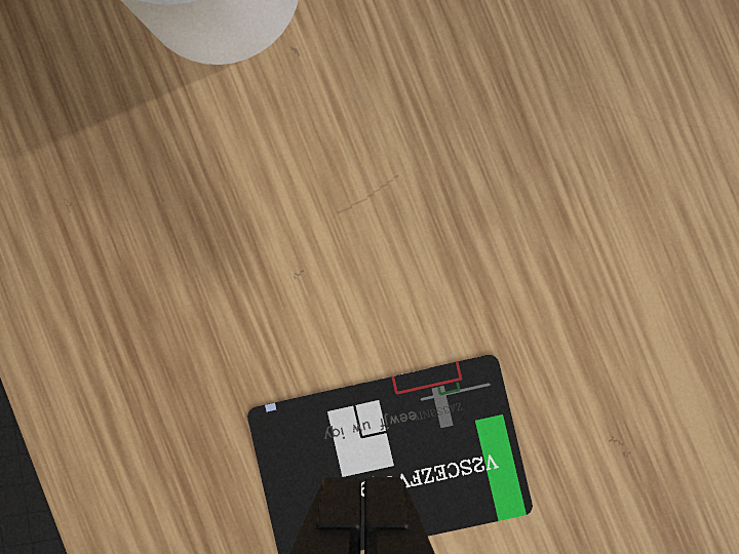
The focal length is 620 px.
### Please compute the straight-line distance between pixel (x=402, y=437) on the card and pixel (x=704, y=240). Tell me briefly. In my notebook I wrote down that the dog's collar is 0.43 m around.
Roughly 0.118 m.

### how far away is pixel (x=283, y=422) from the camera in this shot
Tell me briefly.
The depth is 0.208 m.

